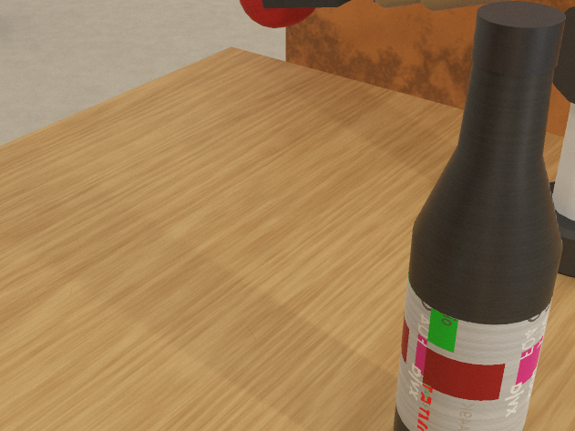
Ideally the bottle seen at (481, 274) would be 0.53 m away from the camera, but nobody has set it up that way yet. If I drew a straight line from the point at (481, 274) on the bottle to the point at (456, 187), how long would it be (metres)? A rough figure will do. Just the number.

0.03

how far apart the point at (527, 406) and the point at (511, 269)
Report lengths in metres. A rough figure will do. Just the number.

0.09

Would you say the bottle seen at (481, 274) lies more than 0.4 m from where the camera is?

no

